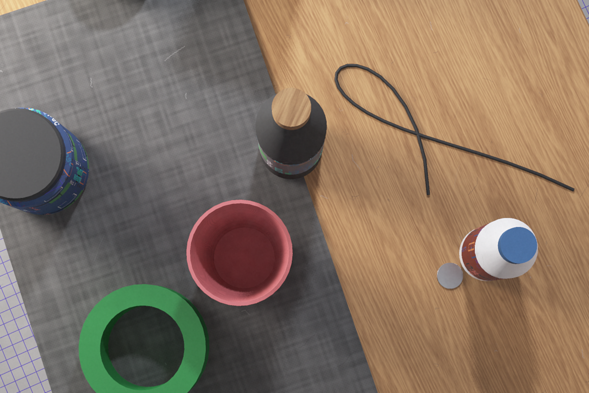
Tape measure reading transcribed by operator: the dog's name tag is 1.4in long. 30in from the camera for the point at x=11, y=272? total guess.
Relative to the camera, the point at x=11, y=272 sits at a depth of 77.6in.
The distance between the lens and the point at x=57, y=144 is 39.6in.
